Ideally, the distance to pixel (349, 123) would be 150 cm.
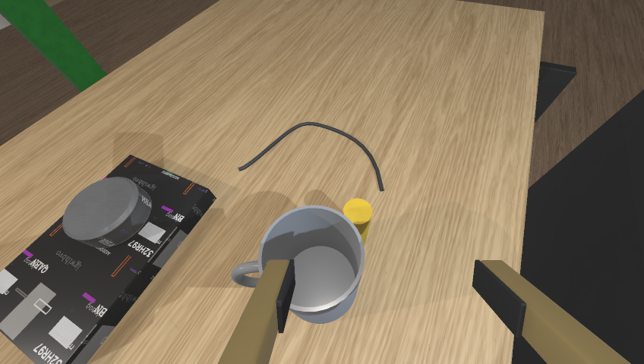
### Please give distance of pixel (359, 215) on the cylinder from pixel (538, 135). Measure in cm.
Approx. 178.4 cm.

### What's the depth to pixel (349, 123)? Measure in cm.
Approx. 43.5 cm.

